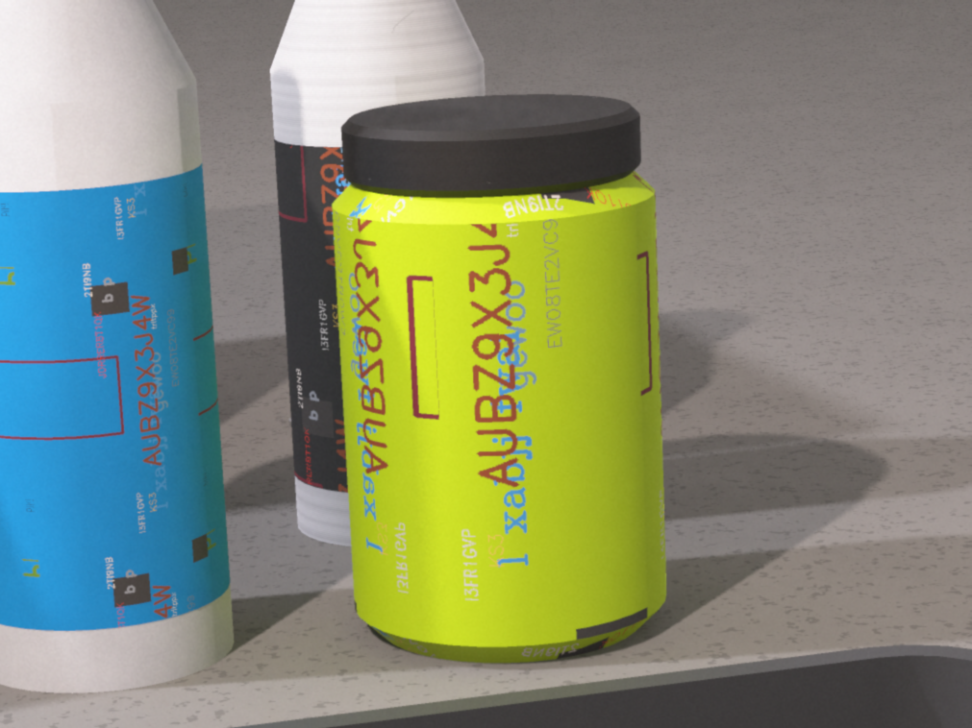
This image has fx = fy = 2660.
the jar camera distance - 59.2 cm
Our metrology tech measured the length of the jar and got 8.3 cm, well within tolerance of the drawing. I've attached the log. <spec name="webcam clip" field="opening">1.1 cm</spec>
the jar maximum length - 8.3 cm
